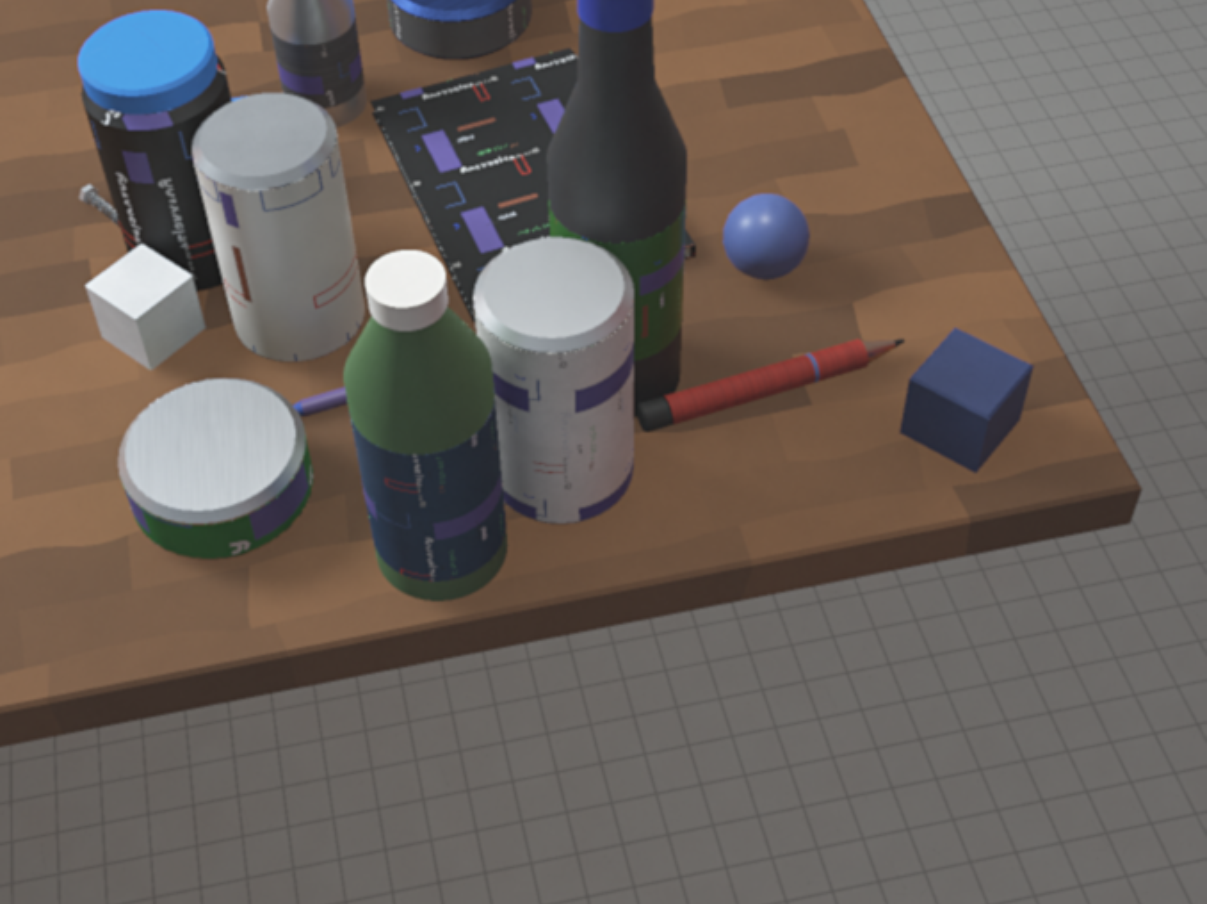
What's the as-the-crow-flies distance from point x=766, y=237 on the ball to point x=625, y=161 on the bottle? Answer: 16 cm
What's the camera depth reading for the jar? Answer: 81 cm
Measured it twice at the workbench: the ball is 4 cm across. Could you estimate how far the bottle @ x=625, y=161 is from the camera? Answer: 69 cm
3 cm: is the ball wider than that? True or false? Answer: True
